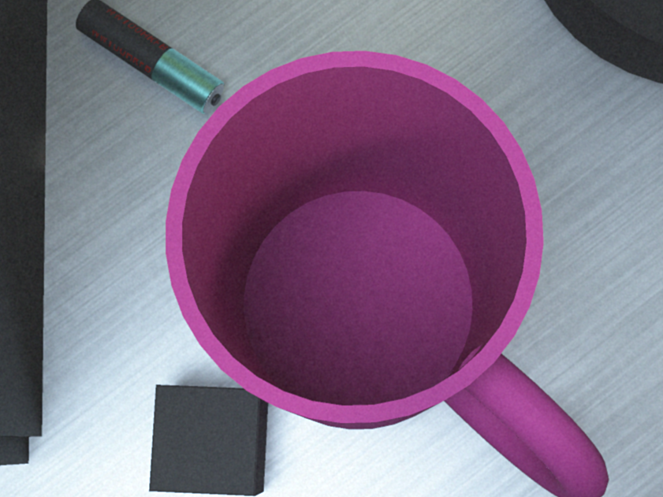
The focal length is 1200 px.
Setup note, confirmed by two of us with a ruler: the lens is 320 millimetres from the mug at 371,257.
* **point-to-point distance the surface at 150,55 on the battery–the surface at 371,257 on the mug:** 81 millimetres
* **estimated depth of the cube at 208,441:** 292 millimetres
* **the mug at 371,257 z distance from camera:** 320 millimetres
